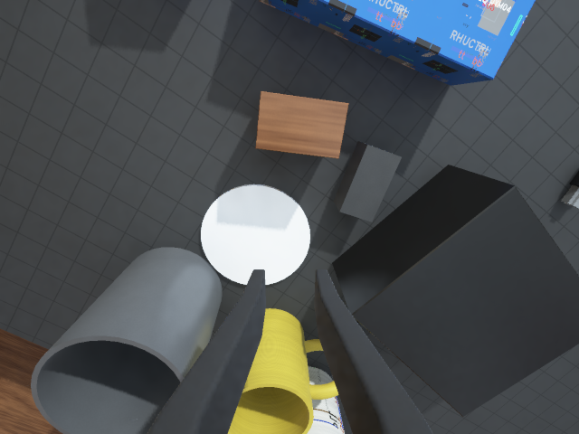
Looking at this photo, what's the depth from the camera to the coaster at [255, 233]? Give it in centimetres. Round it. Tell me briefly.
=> Somewhere near 25 centimeters.
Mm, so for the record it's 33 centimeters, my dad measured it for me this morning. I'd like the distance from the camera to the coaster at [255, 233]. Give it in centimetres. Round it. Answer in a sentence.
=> It's 33 centimeters away.
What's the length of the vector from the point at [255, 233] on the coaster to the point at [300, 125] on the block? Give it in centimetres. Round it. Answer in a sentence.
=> I get 14 centimeters.
